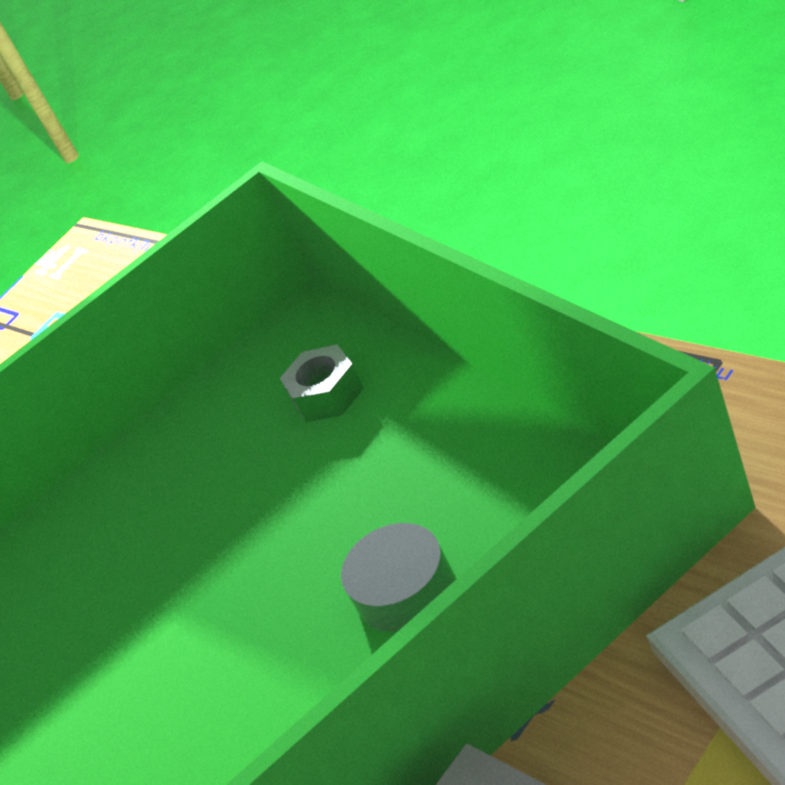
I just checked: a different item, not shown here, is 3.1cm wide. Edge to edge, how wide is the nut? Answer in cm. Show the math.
Distance ≈ 66.9 cm
Edges: (292, 399), (352, 367)
Span in pixels = √((352 - 292)² + (399 - 367)²) = 68 px
Focal length ≈ 1430 px
Real span = distance · span in pixels / focal length = 66.9 · 68 / 1430 = 3.2 cm
